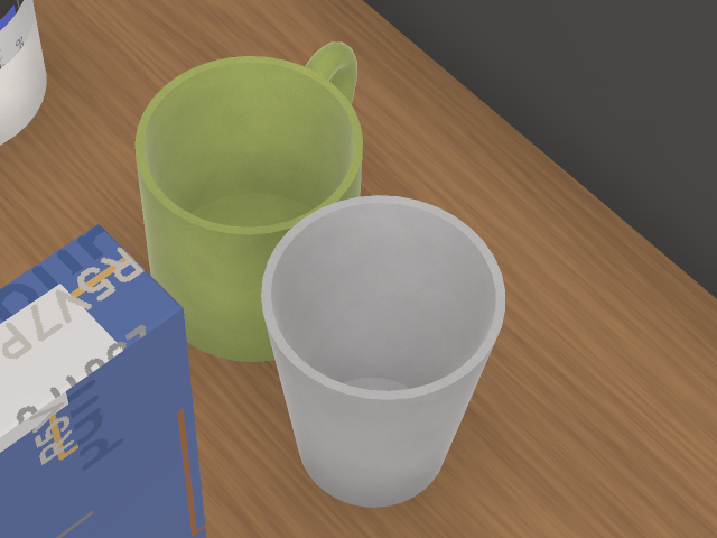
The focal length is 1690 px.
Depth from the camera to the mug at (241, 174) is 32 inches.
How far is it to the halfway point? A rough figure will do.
16 inches
